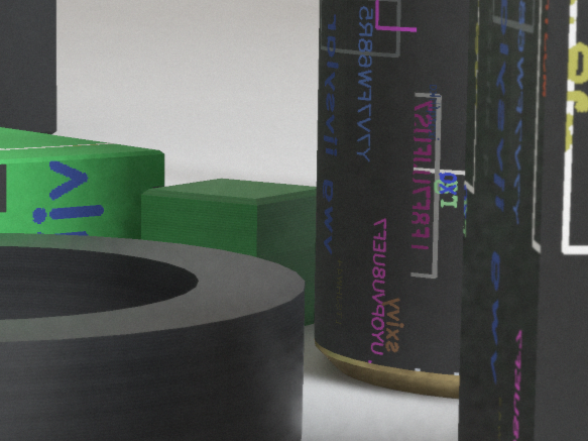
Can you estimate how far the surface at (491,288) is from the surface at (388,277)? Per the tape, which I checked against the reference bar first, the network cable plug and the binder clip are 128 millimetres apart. ~117 millimetres
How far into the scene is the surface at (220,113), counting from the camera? ~979 millimetres
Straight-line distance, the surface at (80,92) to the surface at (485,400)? ~845 millimetres
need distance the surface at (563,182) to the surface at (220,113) ~759 millimetres
